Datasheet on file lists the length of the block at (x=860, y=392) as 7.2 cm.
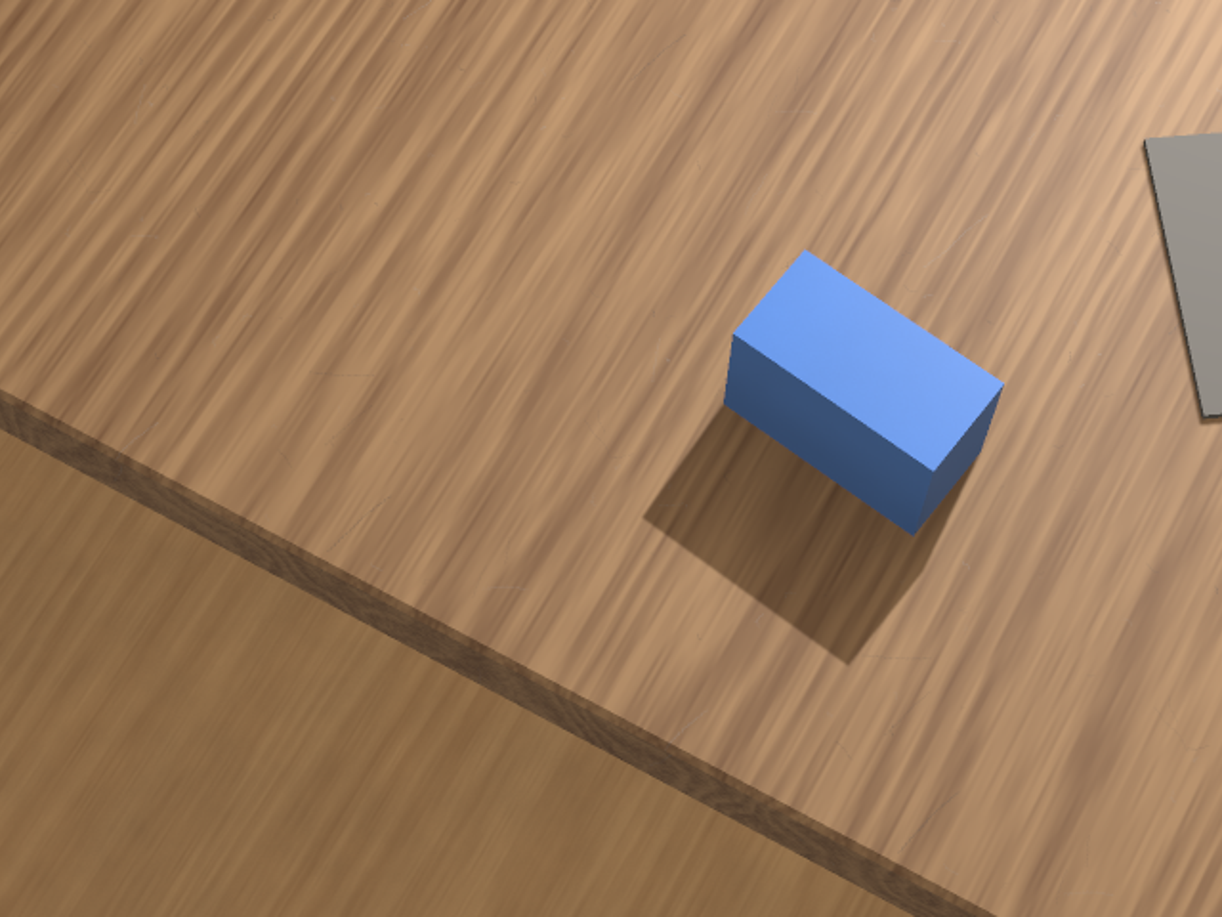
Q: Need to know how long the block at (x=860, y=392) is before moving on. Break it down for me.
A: Actual span = 7.2 cm (your figure)
Answer: 7.2 cm
